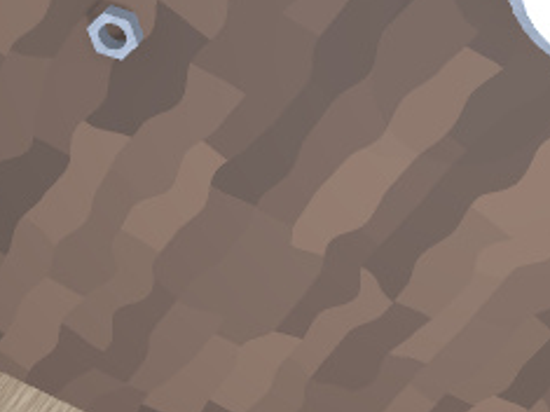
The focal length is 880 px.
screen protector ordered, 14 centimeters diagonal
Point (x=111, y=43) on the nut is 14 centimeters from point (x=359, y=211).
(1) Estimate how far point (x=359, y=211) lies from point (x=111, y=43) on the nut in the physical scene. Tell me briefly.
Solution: Based on your figure, 14 centimeters.
